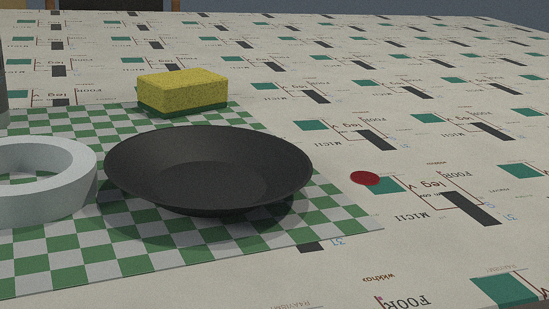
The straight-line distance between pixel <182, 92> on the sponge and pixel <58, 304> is 31.9 cm.
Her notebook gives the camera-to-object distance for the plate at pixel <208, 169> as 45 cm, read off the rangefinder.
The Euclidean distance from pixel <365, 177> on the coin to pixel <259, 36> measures 59.1 cm.
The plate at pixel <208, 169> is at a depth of 45 cm.
